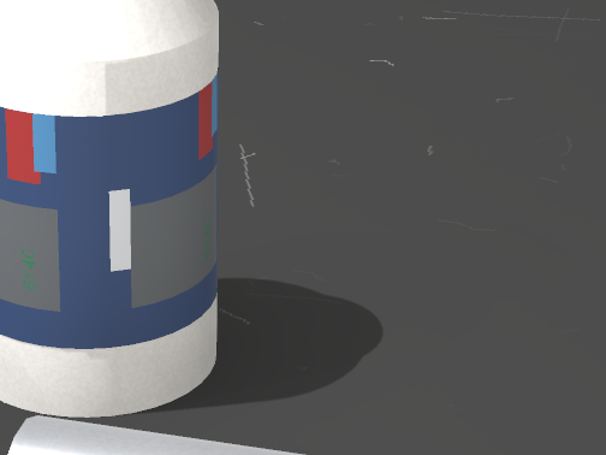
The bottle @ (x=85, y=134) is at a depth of 38 cm.
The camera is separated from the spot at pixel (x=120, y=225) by 39 cm.
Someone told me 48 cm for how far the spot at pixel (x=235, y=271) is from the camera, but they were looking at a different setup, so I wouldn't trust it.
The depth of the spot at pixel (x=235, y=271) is 46 cm.
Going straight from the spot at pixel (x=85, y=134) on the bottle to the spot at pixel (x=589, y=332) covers 12 cm.
